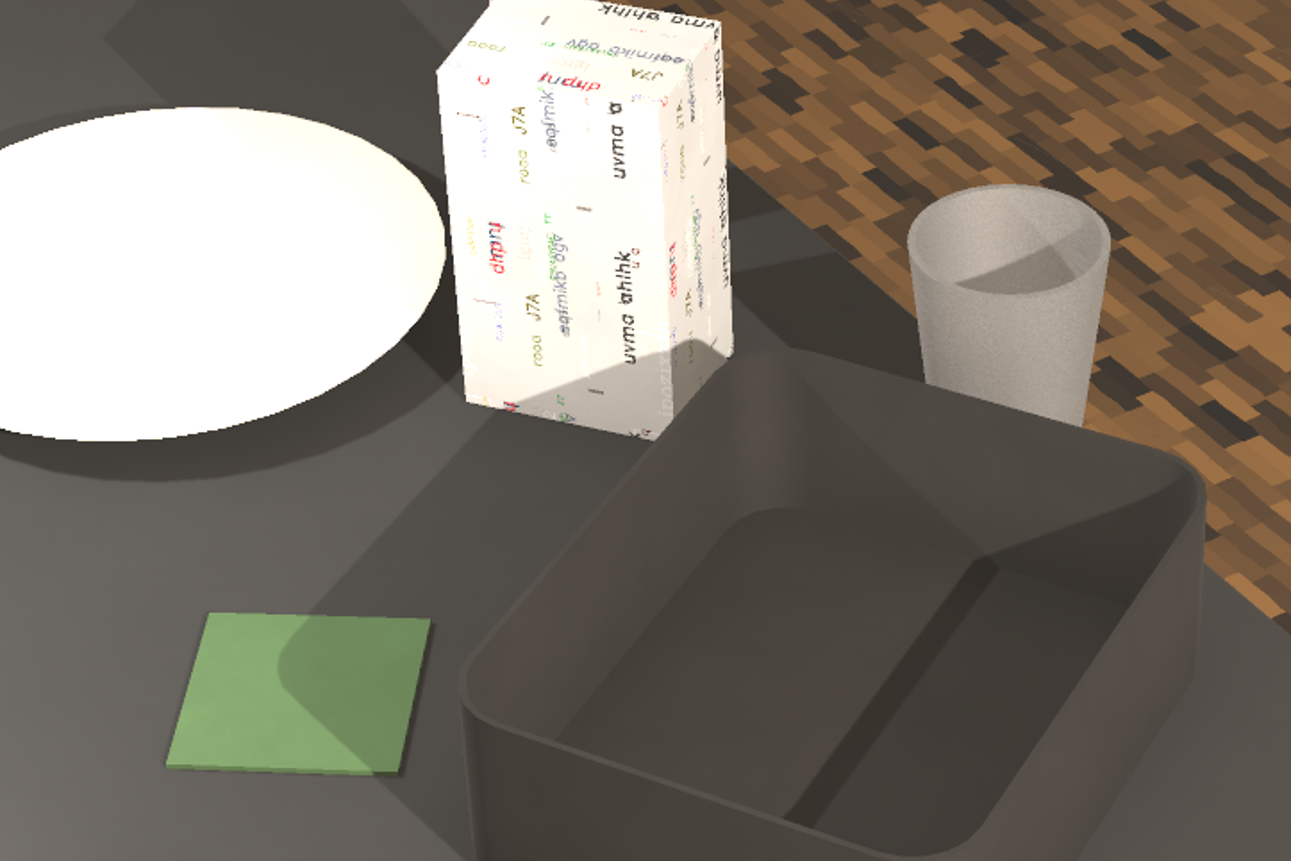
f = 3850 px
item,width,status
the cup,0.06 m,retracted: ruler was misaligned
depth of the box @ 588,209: 1.5 m
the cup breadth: 0.07 m
